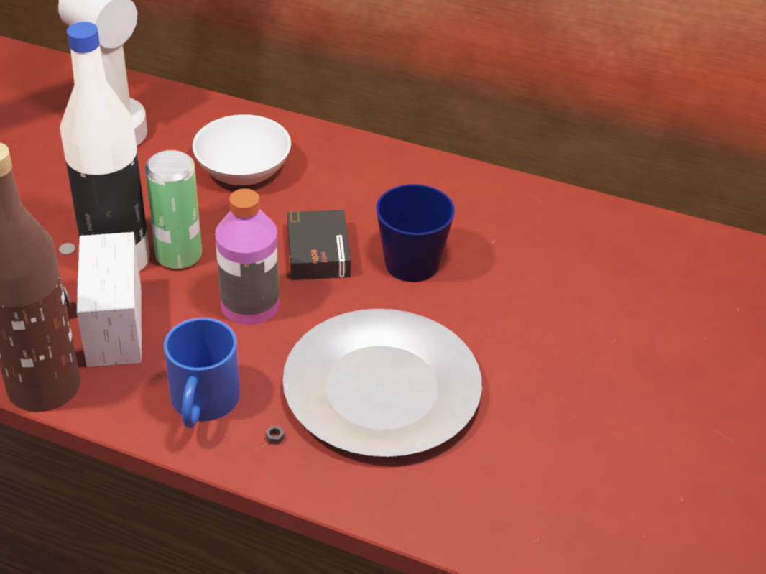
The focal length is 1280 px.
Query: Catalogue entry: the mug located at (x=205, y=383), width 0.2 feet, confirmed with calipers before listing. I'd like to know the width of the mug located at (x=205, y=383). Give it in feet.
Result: 0.2 feet
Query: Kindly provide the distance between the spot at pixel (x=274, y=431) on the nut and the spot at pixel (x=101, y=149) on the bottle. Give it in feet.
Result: about 1 foot
